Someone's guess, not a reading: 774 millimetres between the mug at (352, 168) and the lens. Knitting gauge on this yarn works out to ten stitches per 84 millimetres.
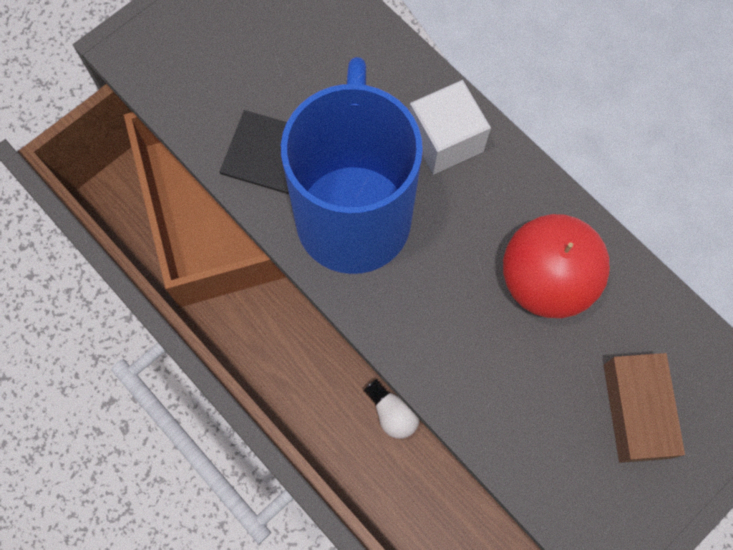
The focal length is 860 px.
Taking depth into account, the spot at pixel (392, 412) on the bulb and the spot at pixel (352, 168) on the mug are 166 millimetres apart.
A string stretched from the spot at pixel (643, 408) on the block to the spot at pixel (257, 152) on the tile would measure 278 millimetres.
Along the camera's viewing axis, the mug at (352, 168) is 542 millimetres out.
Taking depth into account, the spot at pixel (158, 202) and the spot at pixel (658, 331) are 362 millimetres apart.
